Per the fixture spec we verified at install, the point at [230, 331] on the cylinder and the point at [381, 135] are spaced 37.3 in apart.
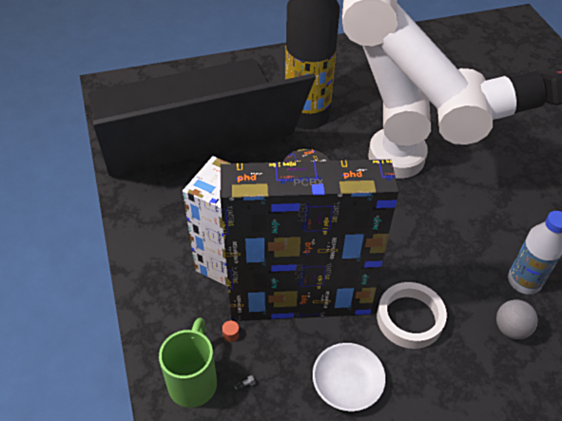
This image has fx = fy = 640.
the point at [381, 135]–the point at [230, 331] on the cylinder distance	37.3 in
